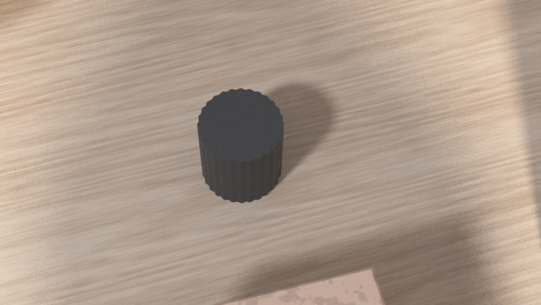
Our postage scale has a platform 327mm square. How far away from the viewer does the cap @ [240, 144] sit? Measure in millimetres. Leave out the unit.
262
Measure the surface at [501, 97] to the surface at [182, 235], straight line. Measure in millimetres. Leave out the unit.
123
